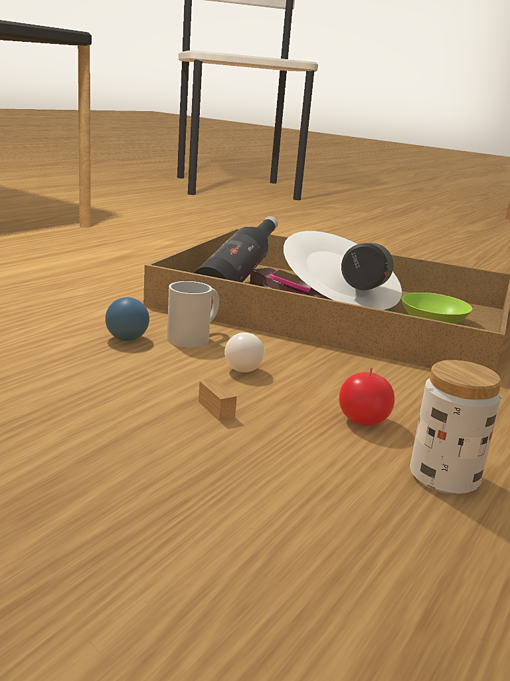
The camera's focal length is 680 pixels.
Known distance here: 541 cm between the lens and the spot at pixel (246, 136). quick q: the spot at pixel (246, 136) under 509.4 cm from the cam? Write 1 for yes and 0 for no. 0
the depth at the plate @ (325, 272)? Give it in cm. 143.5 cm.
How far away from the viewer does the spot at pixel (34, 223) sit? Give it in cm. 193.4 cm.
